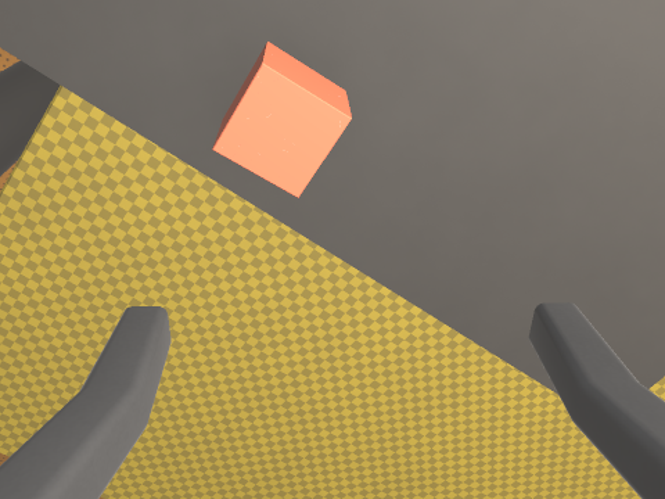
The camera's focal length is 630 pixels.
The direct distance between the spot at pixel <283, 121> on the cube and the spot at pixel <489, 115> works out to 0.154 m.
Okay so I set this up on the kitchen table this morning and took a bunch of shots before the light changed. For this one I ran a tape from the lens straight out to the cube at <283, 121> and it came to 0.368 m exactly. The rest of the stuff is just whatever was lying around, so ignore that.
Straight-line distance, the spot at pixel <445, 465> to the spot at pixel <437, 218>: 0.268 m.
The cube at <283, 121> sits 0.368 m from the camera.
